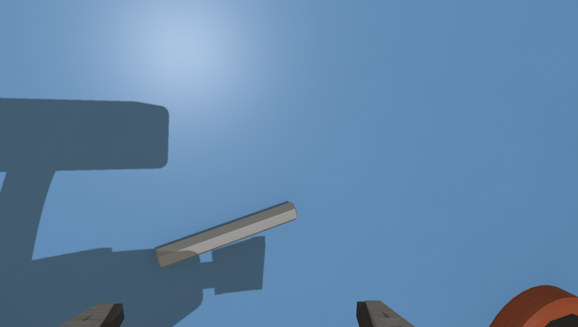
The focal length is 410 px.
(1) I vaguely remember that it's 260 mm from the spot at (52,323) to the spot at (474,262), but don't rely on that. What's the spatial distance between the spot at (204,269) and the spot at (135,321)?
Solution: 37 mm
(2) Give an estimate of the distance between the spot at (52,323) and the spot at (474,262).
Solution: 222 mm
